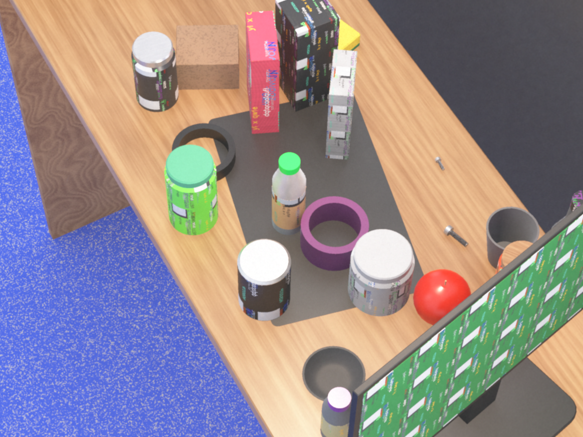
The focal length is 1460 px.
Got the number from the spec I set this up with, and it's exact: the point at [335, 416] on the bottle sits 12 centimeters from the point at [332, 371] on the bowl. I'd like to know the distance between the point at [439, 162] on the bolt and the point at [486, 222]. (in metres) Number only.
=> 0.16
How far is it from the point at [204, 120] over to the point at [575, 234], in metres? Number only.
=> 0.7
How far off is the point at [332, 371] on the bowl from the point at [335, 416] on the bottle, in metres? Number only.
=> 0.12
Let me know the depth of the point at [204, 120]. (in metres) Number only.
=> 2.11
